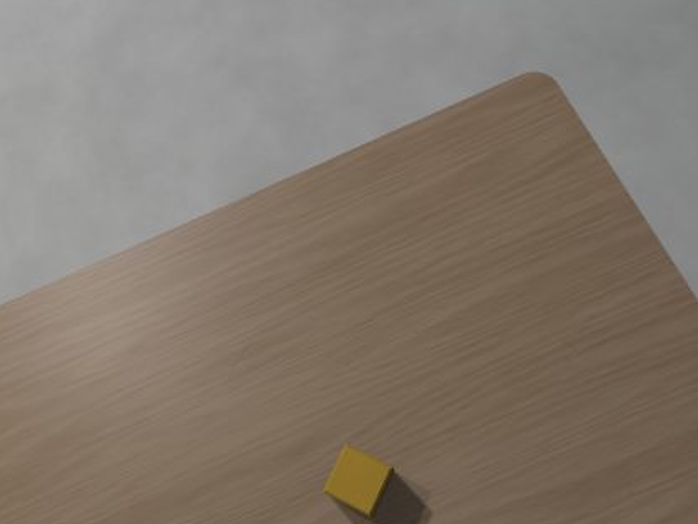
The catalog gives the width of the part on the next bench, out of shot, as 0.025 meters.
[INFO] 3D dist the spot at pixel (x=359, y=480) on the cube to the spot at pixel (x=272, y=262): 0.139 meters
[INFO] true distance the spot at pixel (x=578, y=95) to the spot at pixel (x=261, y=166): 0.196 meters
